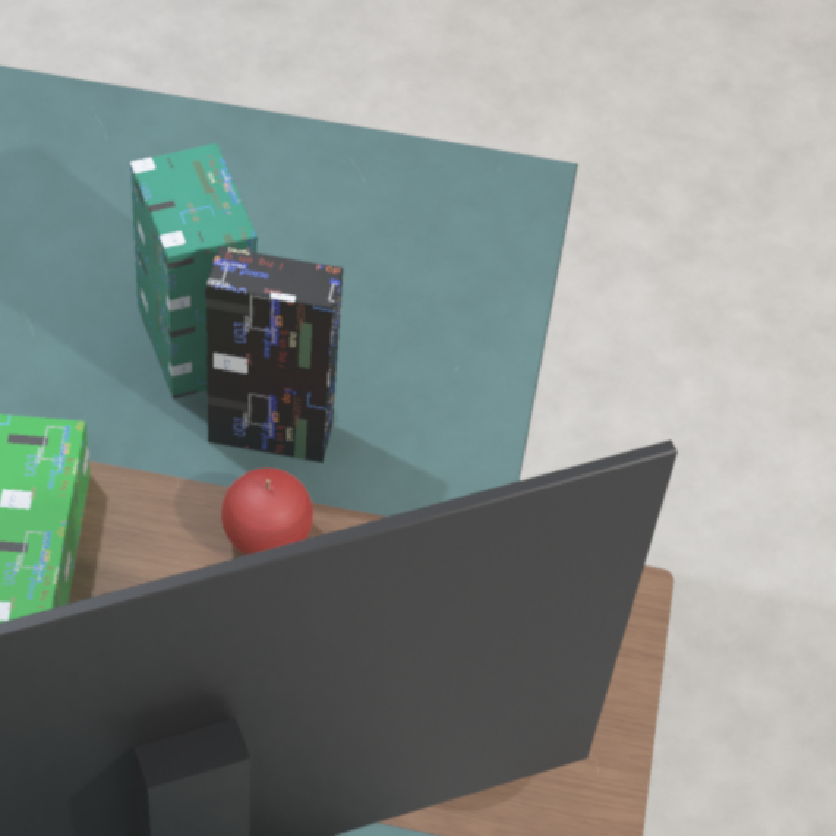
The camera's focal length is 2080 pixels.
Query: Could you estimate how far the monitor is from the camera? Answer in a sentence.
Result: The camera sees the monitor at a depth of 1057 mm.
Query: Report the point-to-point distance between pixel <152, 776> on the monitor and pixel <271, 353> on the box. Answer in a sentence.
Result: The distance from pixel <152, 776> on the monitor to pixel <271, 353> on the box is 449 mm.
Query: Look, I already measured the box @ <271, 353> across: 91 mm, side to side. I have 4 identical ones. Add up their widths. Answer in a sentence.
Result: That comes to 364 mm.
